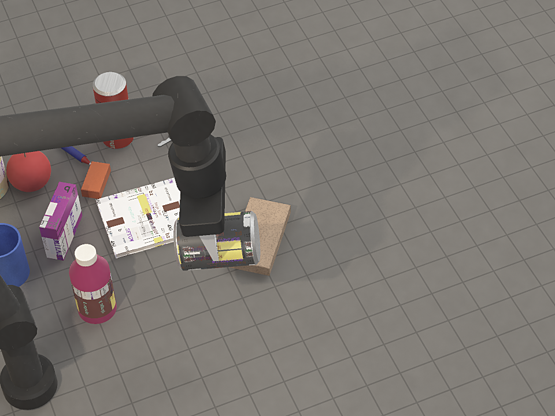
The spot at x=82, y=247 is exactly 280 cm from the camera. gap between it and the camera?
280 cm.
